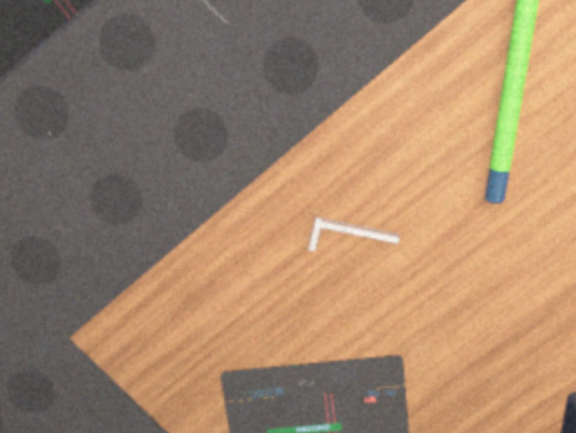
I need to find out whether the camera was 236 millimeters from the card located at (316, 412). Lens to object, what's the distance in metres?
Depth: 0.422 m.

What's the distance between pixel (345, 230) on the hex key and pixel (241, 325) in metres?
About 0.067 m apart.

